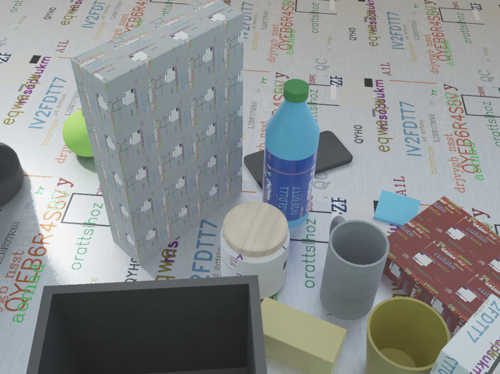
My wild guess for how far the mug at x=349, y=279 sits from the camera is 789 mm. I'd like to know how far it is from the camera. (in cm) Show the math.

True size ≈ 6.5 cm
Opposite edges: (324, 264), (380, 275)
Size in pixels = √((380 − 324)² + (275 − 264)²) = 57 px
Focal length ≈ 600 px
Distance = focal length × true size / size in pixels = 600 × 6.5 / 57 = 68.4 cm
